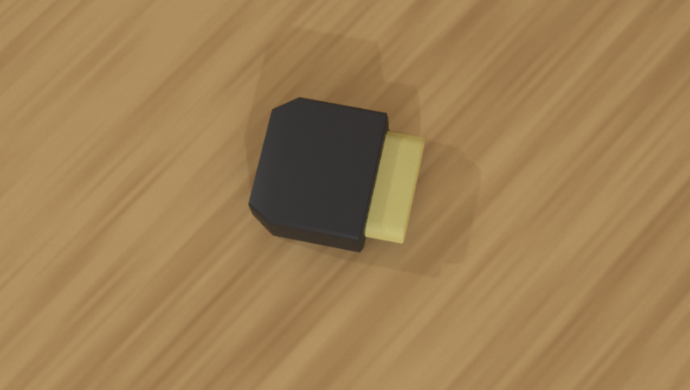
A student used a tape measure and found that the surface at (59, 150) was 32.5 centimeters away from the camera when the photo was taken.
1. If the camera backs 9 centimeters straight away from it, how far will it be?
41.5 centimeters.
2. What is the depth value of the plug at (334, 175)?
About 30.6 centimeters.
